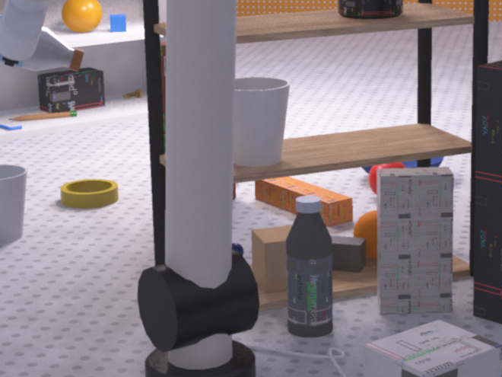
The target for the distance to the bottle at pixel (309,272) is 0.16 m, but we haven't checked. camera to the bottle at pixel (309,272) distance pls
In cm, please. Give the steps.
True span ≈ 17.1 cm
Opposite edges: (308, 196), (310, 337)
Span in the image = √((310 − 308)² + (337 − 196)²) = 141 px
Focal length ≈ 1300 px
Depth = focal length × true span / span in the image = 1300 × 17.1 / 141 = 157.7 cm
